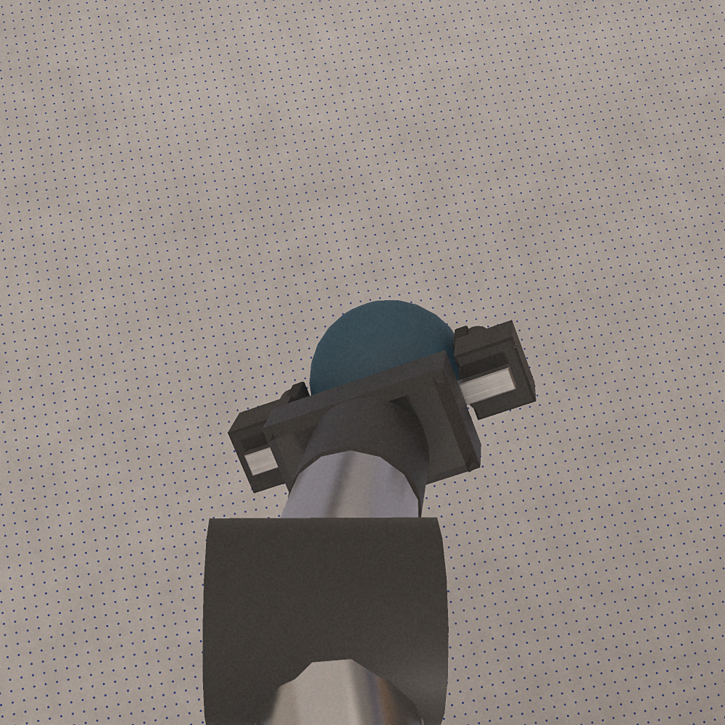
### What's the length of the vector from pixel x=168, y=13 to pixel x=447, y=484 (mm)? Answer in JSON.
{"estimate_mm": 732}

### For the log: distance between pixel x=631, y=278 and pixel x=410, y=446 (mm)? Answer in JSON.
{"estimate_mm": 1217}

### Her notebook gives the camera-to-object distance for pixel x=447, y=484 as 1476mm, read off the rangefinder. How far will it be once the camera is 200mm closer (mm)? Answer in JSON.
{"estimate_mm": 1276}

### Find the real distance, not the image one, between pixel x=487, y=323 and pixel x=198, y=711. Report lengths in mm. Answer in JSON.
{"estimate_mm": 566}

